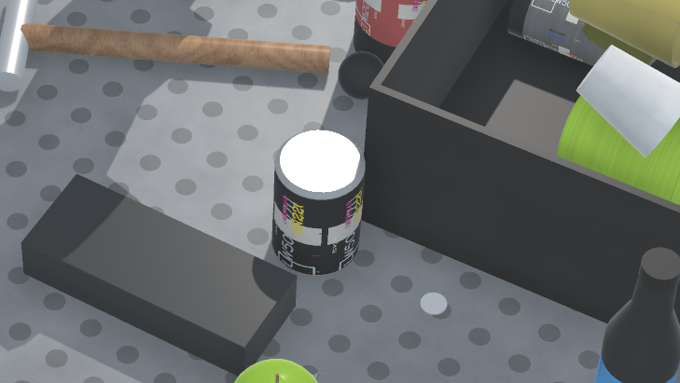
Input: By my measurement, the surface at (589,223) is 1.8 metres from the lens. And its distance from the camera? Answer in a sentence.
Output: The camera is separated from the surface at (589,223) by 1.8 metres.
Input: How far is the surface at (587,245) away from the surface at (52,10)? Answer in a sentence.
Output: In the real scene, the surface at (587,245) and the surface at (52,10) are separated by 0.5 metres, point to point.
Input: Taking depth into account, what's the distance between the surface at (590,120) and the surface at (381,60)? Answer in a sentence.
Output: In the real scene, the surface at (590,120) and the surface at (381,60) are separated by 0.19 metres, point to point.
